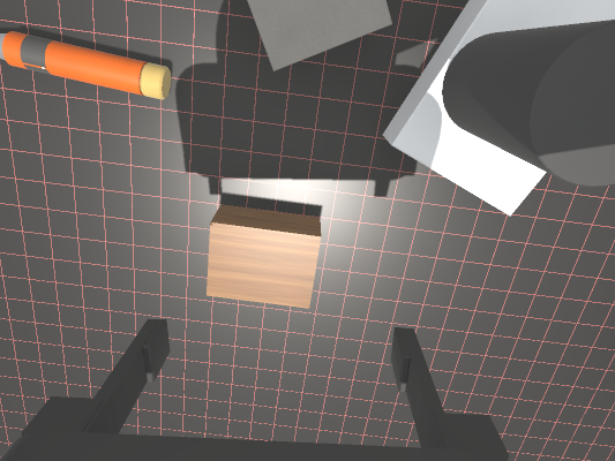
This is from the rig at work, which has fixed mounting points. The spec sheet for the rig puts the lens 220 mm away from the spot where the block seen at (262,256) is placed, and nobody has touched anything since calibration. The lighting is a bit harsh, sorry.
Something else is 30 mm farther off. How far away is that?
250 mm
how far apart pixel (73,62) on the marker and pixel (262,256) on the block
around 129 mm
